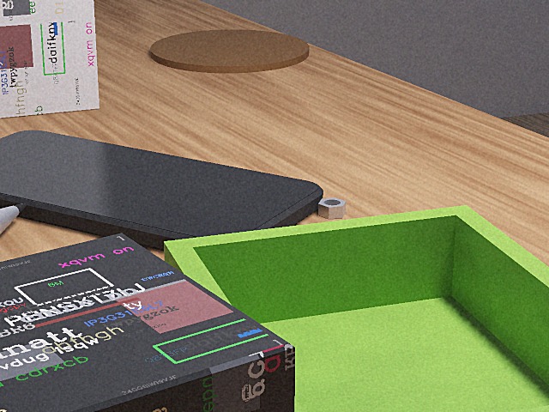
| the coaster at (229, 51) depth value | 0.708 m |
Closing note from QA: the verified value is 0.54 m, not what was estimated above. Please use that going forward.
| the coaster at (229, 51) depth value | 0.54 m |
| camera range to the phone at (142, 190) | 0.362 m |
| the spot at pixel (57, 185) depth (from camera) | 0.366 m |
